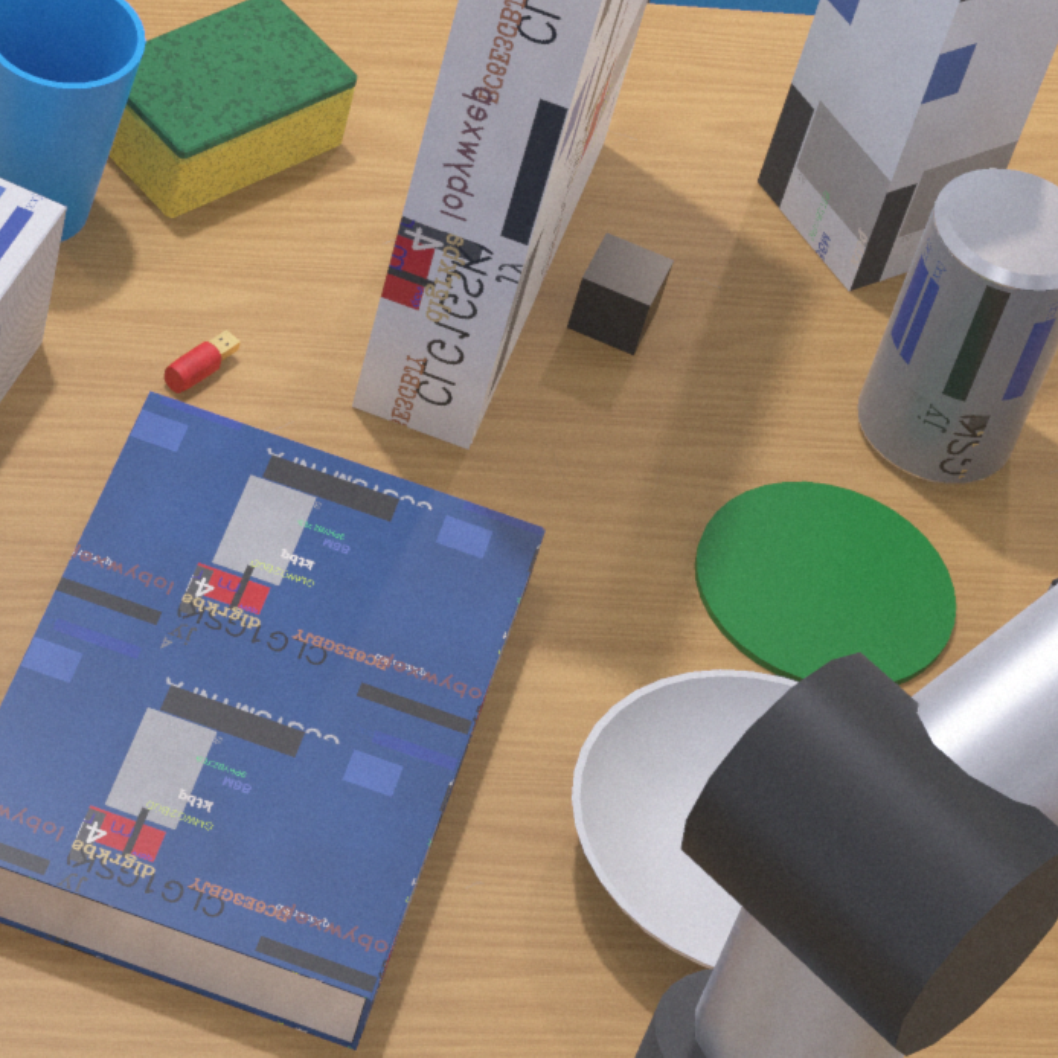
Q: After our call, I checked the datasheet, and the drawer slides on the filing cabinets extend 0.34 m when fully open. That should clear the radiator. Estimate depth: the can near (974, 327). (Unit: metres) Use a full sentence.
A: The camera is separated from the can near (974, 327) by 1.65 m.
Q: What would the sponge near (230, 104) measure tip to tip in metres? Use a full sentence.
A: The longest visible dimension of the sponge near (230, 104) is 0.1 m.
